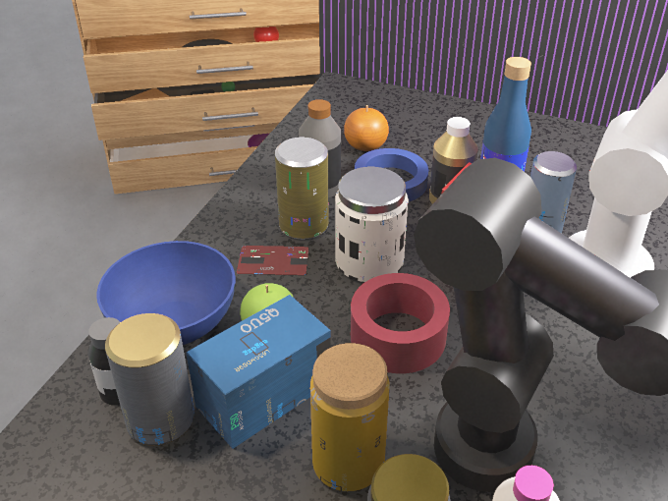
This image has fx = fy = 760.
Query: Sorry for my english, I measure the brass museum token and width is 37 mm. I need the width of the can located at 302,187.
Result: 63 mm
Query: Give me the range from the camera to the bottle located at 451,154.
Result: 1012 mm
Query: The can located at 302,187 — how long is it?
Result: 132 mm
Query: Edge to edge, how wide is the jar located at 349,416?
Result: 66 mm
